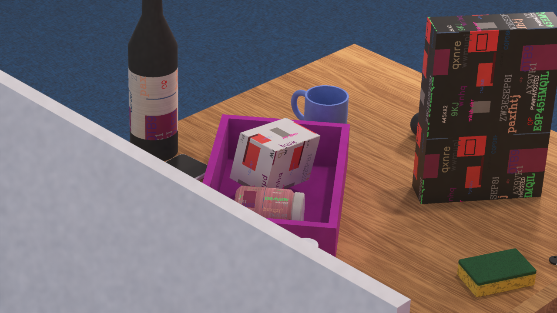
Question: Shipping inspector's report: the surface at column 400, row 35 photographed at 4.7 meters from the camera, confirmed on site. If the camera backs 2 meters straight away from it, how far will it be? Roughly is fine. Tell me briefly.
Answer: Going by the figure you gave, it's 6.7 meters.

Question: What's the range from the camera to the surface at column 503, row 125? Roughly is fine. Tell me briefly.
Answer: The depth is 2.2 meters.

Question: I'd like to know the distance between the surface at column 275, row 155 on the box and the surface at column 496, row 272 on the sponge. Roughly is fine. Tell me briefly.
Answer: It comes to 0.4 meters.

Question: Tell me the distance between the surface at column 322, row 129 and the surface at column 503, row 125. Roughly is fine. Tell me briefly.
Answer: 0.3 meters

